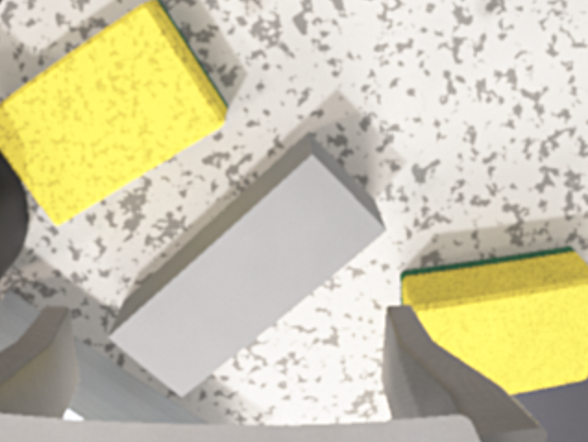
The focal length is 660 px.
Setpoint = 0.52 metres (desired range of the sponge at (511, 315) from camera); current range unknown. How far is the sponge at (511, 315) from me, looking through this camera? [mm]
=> 284
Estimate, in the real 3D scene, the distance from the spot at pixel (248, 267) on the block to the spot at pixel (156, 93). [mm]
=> 81
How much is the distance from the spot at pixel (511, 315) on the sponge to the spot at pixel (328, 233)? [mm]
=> 92
